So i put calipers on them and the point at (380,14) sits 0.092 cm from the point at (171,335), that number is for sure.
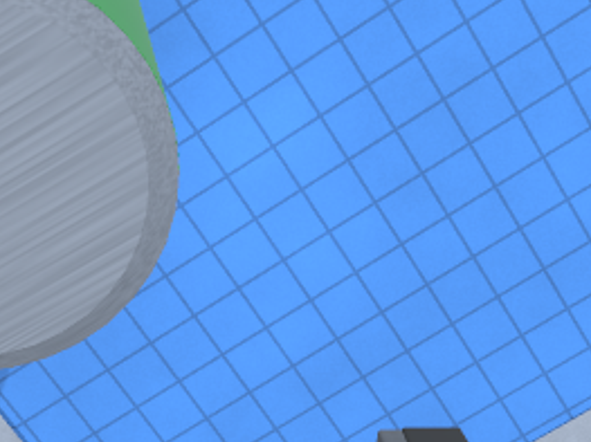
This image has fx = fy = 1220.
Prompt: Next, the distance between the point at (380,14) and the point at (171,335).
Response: That 0.092 cm doesn't fit this picture. I'd estimate 0.092 m.

